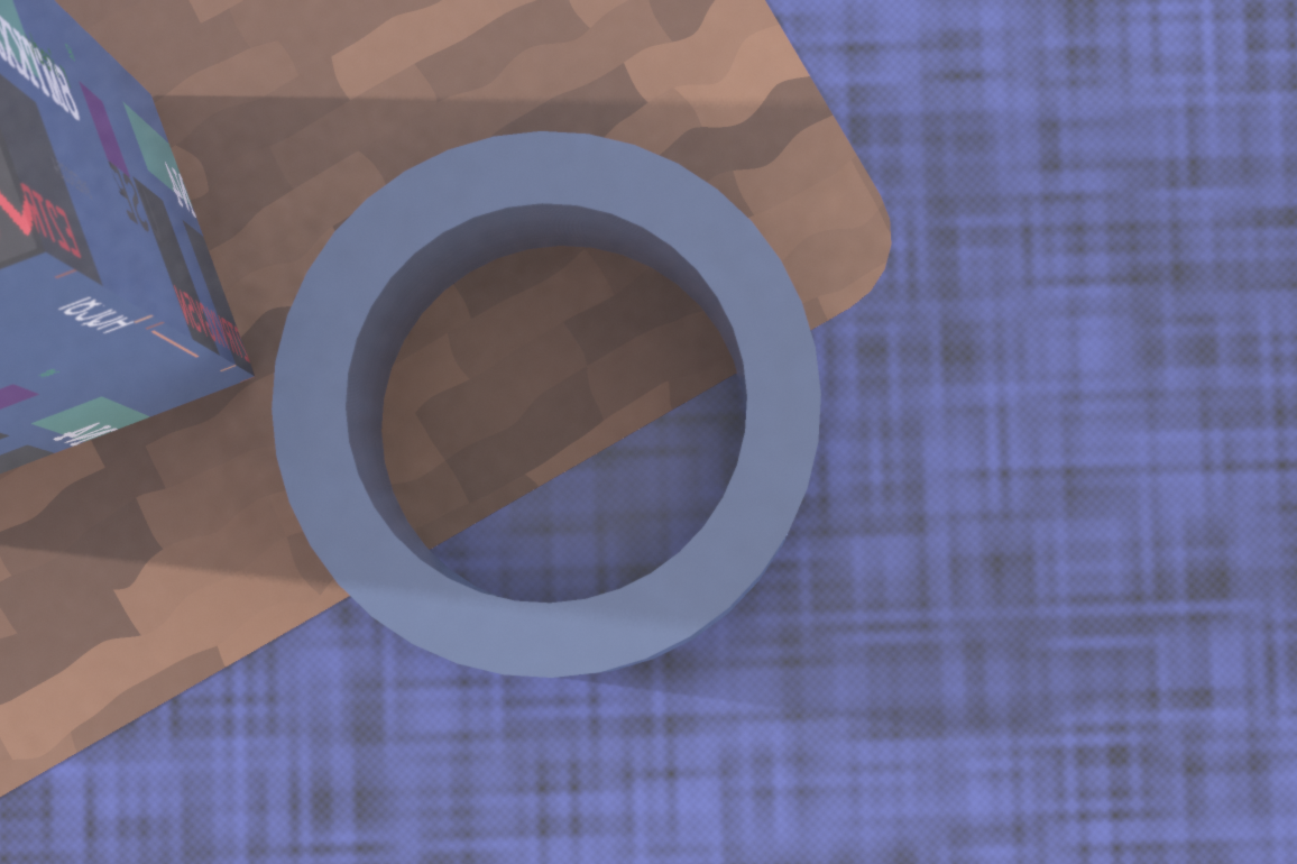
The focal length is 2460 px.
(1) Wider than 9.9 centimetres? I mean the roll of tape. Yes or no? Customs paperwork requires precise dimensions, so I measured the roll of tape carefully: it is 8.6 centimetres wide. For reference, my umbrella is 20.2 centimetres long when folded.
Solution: No
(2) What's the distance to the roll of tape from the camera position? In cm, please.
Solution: 39.9
